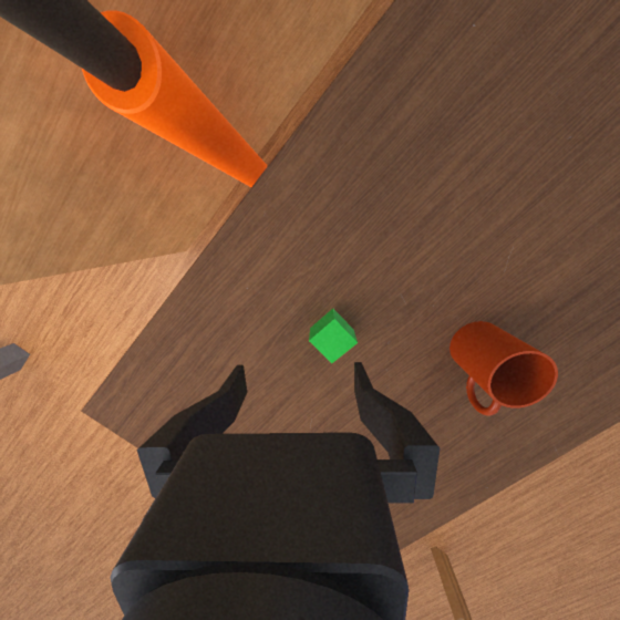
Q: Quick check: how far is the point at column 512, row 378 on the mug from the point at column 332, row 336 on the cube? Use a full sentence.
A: Taking depth into account, the point at column 512, row 378 on the mug and the point at column 332, row 336 on the cube are 24.5 centimetres apart.
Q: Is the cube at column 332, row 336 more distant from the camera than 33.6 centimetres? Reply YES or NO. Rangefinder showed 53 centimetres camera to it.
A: YES
